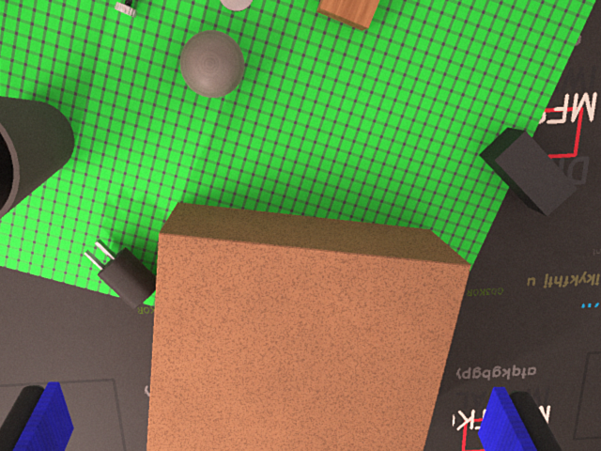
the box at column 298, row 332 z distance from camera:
13 in
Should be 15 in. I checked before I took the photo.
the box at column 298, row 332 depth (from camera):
15 in
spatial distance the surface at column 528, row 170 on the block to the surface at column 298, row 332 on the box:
9 in
